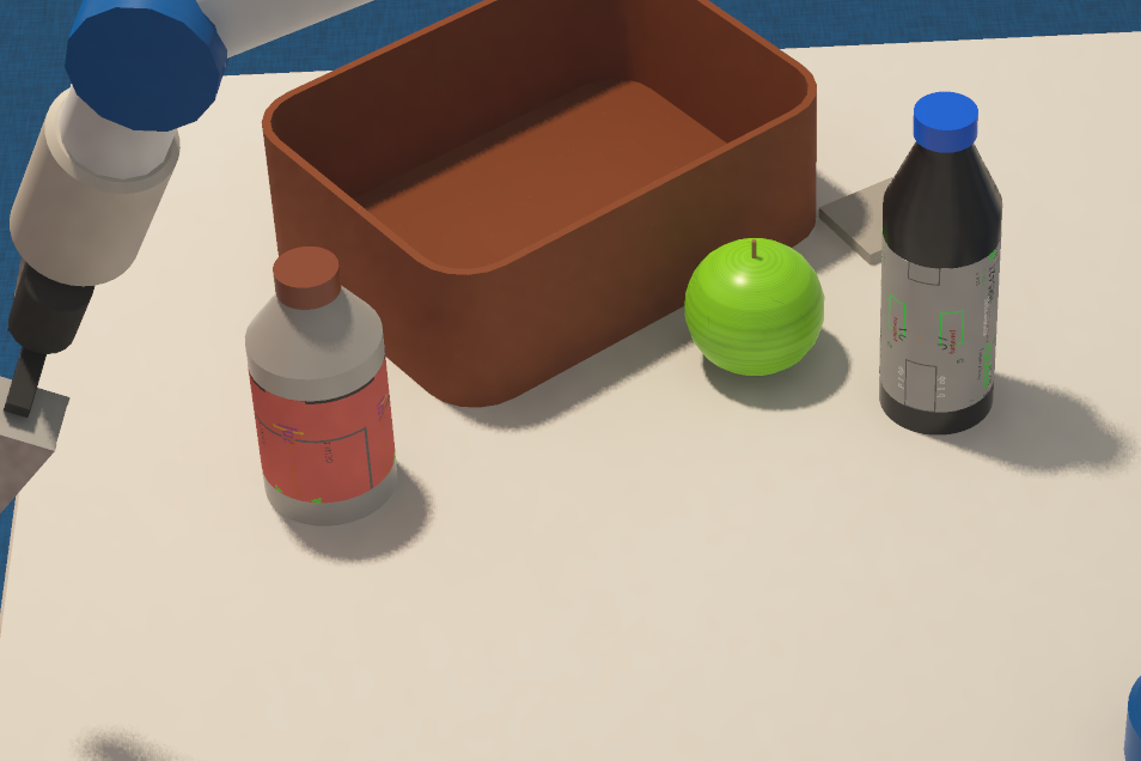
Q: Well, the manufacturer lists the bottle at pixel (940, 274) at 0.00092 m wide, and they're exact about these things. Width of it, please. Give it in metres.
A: About 0.06 m, going by the photo. Is 0.00092 m a typo?
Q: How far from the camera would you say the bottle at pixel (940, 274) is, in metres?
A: 1.61 m
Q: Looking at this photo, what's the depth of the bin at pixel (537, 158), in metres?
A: 1.83 m
